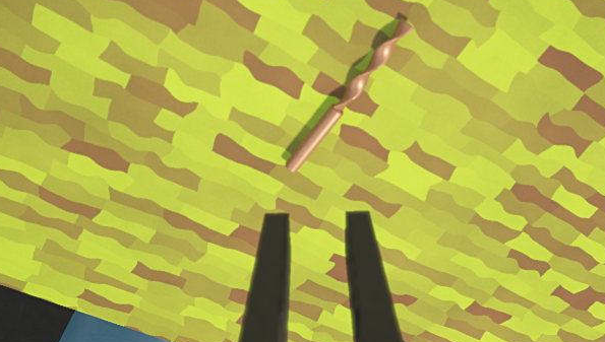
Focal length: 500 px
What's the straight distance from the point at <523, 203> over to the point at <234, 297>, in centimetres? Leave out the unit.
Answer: 16.6
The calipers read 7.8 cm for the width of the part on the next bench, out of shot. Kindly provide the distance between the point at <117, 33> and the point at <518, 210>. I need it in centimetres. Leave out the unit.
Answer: 20.7
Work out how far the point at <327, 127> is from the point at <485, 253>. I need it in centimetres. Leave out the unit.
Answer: 12
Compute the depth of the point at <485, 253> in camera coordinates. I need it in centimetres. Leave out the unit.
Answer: 26.8
